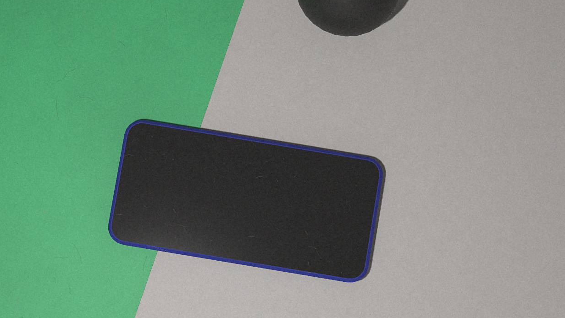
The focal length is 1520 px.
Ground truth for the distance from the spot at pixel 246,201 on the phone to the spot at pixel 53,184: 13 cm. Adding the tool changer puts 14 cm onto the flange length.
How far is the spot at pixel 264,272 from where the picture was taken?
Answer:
~101.5 cm
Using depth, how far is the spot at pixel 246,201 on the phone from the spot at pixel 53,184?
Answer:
13 cm
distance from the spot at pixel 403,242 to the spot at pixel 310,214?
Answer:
~6.6 cm
